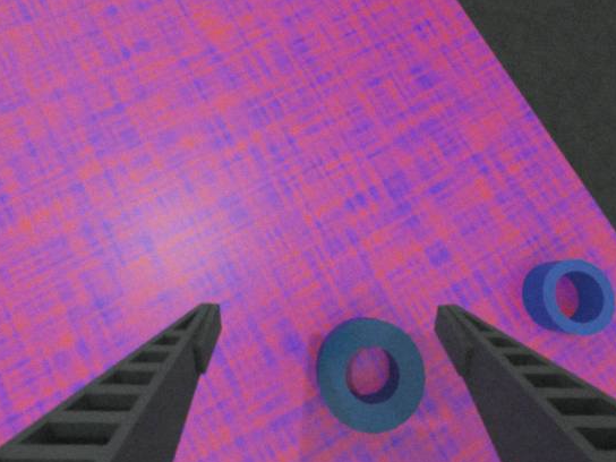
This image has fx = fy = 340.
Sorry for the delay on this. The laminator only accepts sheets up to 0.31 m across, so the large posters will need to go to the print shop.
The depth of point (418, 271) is 0.23 m.
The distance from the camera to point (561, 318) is 0.21 m.
